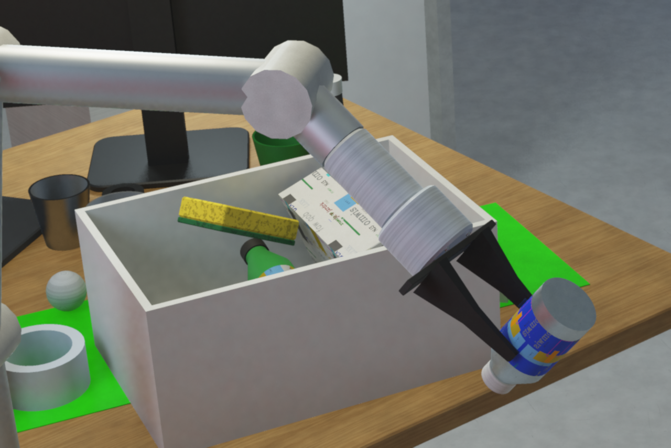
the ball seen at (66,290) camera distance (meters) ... 2
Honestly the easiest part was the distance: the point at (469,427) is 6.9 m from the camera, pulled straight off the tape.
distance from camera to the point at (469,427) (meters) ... 6.9
